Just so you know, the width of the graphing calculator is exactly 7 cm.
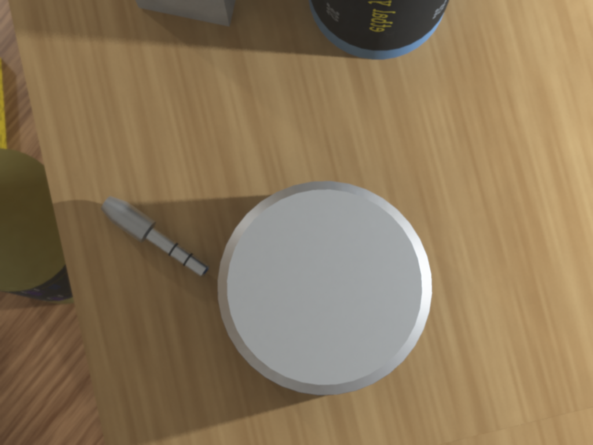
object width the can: 8 cm.
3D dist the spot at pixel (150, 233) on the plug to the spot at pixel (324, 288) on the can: 8 cm.
